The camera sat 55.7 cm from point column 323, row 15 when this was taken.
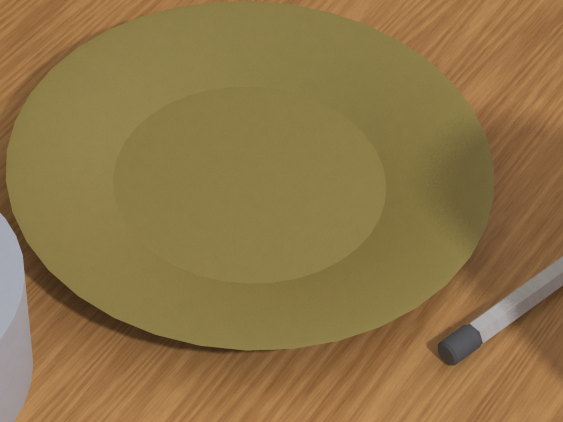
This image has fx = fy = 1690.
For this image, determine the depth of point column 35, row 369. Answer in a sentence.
Relative to the camera, point column 35, row 369 sits at a depth of 46.8 cm.
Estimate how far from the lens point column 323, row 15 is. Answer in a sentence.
Measured from the camera, point column 323, row 15 is 55.7 cm away.
